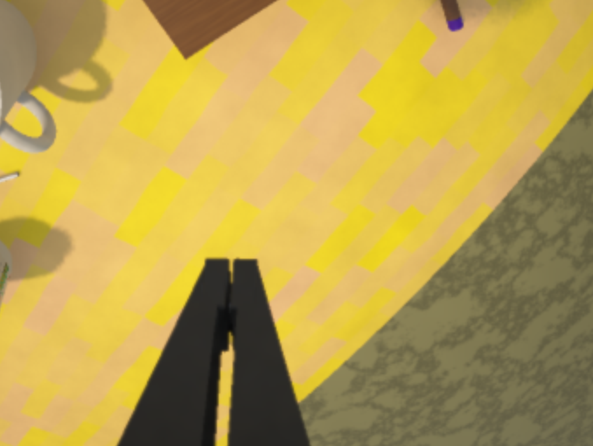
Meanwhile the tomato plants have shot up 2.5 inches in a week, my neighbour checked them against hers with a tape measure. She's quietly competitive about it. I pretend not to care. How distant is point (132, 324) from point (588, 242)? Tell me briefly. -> The vector from point (588, 242) to point (132, 324) has a length of 77.2 inches.
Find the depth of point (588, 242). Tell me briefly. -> Point (588, 242) has a depth from the camera of 75.5 inches.
